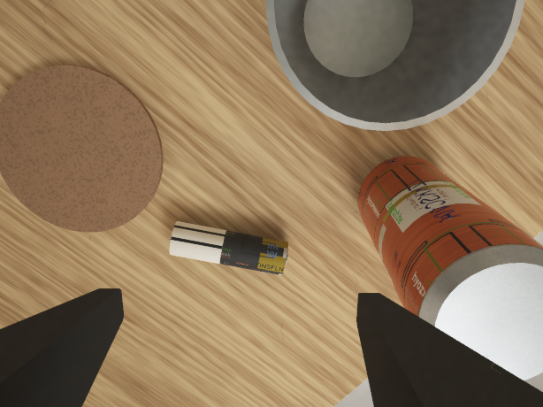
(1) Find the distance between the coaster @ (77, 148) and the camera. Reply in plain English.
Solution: Close to 10.1 inches.
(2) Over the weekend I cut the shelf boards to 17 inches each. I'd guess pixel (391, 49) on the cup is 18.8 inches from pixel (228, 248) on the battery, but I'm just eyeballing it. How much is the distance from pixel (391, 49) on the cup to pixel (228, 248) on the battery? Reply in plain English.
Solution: Roughly 5.7 inches.
